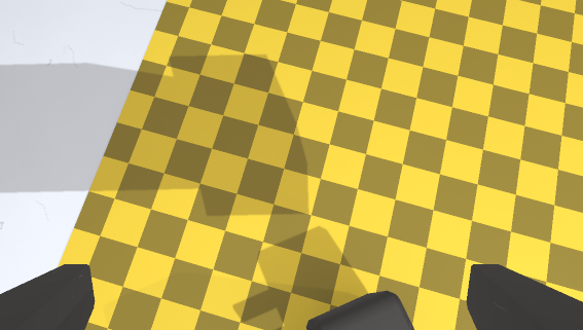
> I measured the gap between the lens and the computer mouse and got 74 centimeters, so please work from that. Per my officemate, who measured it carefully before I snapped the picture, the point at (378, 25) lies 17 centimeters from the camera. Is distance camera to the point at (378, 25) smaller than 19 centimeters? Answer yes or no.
yes
